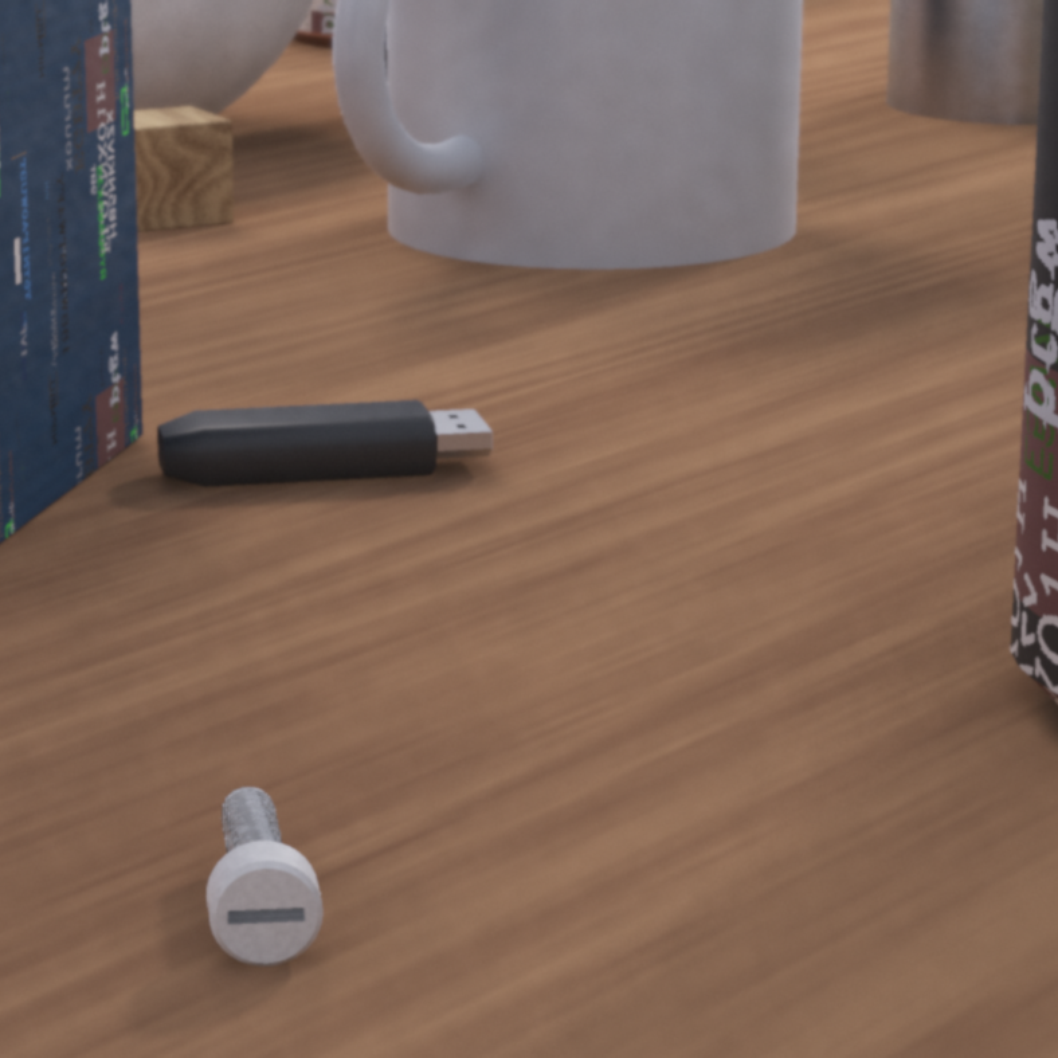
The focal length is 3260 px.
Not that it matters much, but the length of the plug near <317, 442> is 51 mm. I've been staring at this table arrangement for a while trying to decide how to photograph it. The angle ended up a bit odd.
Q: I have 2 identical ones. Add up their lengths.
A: That would be 102 mm.
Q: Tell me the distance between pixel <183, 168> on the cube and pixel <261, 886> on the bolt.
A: Straight line: 383 mm.
